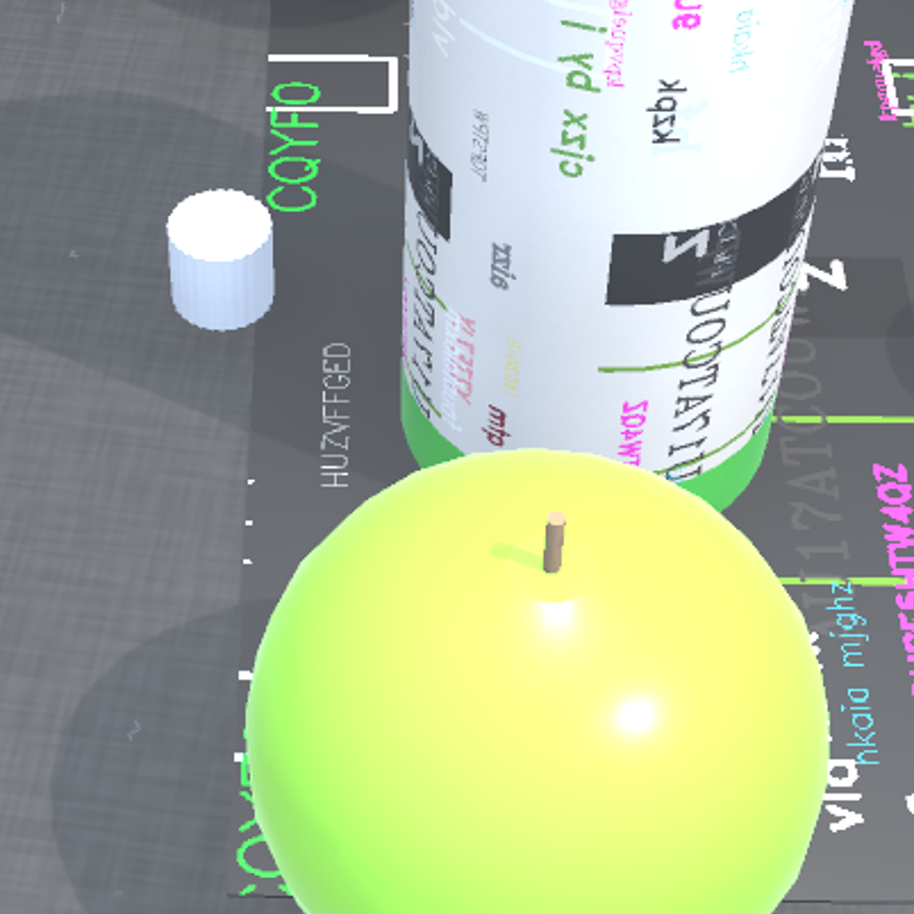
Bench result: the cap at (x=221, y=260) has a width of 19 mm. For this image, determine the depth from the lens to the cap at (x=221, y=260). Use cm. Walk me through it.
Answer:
Actual size = 1.9 cm (from the question)
Edge pixels: (172, 263), (271, 256)
Size in pixels = sqrt((271 - 172)^2 + (263 - 256)^2) = 99 px
Focal length: about 2440 px
Depth = focal length * actual size / size in pixels = 2440 * 1.9 / 99 = 46.8 cm
